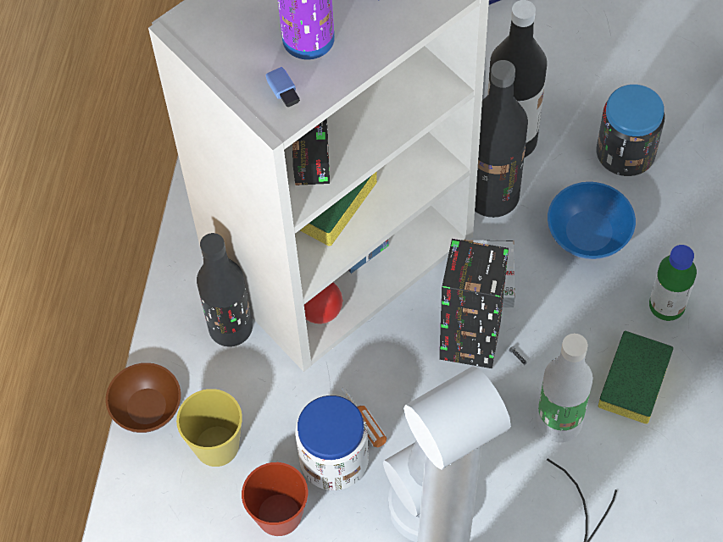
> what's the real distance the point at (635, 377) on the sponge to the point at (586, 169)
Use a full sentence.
As the crow flies, the point at (635, 377) on the sponge to the point at (586, 169) is 0.34m.
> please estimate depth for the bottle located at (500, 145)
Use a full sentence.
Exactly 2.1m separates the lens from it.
Measured from the camera, the bottle located at (500, 145) is 2.1m away.
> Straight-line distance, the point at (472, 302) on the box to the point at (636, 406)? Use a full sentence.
A string stretched from the point at (472, 302) on the box to the point at (636, 406) would measure 0.27m.
